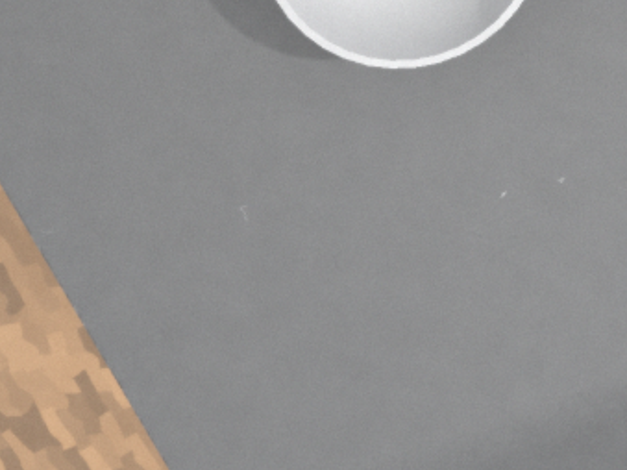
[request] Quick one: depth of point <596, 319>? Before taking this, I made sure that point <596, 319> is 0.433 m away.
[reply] 0.433 m
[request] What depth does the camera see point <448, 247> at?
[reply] 0.418 m
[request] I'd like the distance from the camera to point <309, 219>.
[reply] 0.412 m
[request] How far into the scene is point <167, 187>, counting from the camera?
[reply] 0.406 m
